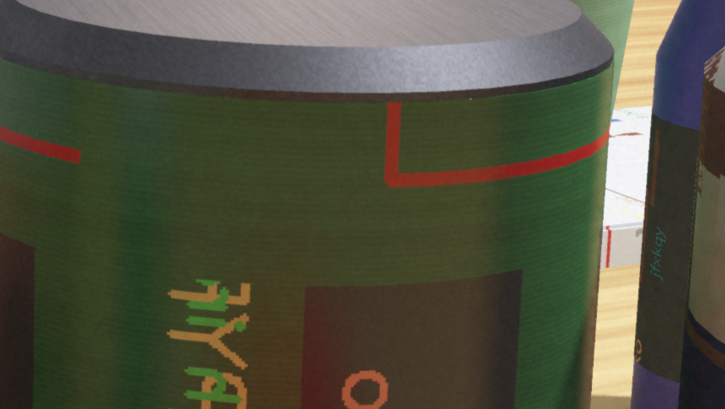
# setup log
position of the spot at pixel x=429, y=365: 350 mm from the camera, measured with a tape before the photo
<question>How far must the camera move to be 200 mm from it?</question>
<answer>150 mm</answer>
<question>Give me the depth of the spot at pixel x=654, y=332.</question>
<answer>635 mm</answer>
